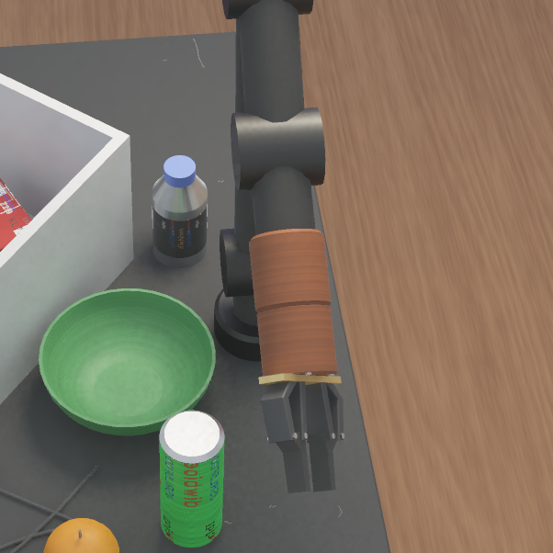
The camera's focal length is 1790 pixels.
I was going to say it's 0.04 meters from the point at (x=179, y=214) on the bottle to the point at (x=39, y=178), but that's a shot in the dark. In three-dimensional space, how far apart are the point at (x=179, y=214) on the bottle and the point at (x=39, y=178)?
0.15 meters

